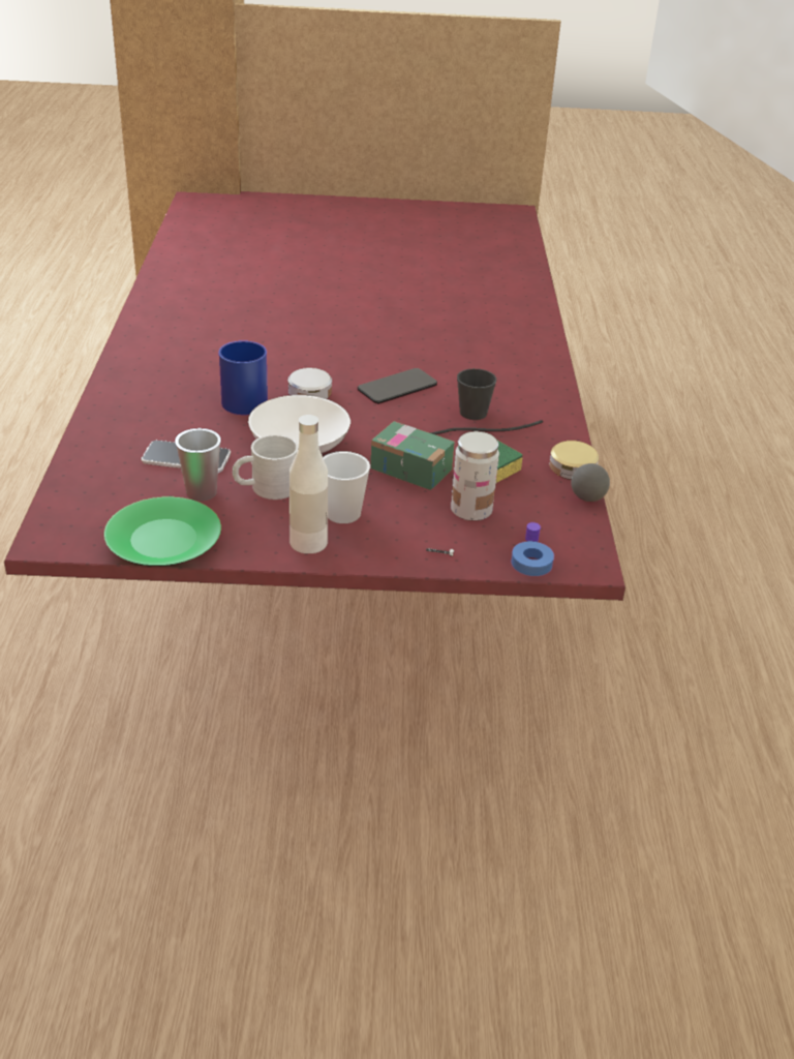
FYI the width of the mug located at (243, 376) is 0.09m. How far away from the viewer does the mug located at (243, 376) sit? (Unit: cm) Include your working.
Real span = 9.0 cm (your figure)
Opposite edges: (220, 377), (267, 377)
Span in pixels = 267 − 220 = 47 px
Focal length ≈ 1150 px
Distance from the camera = focal length × real span ÷ span in pixels = 1150 × 9.0 ÷ 47 = 220.2 cm
